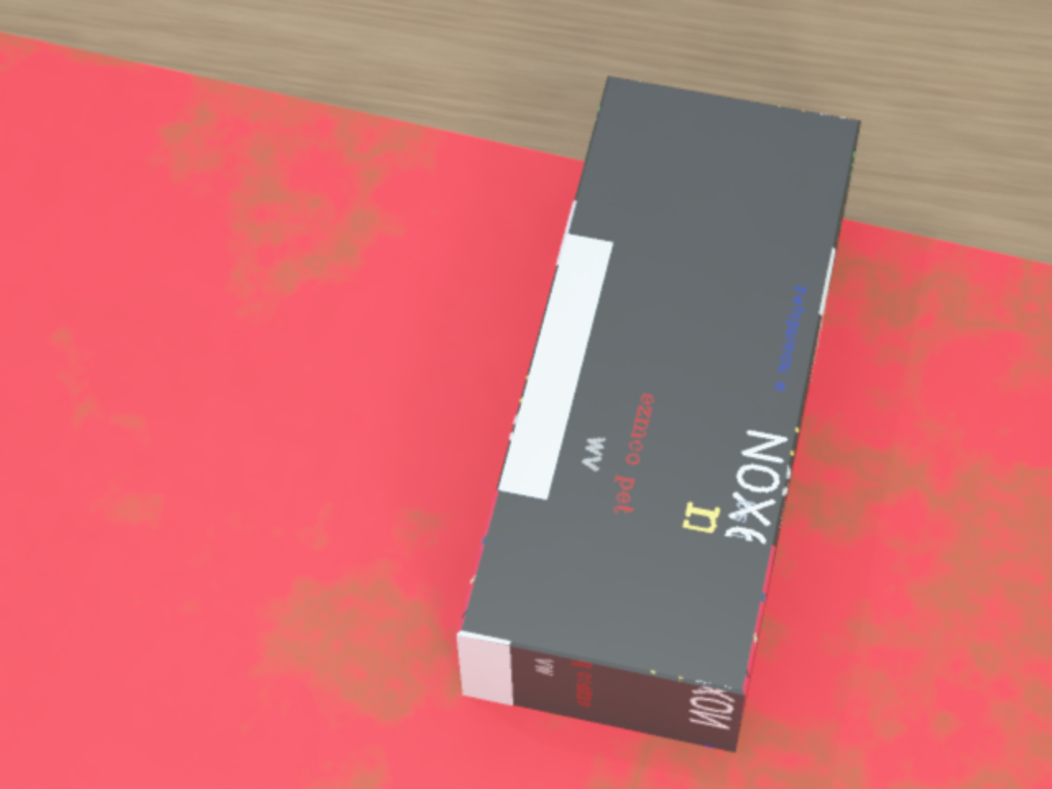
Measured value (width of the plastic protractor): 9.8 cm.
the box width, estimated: 7 cm
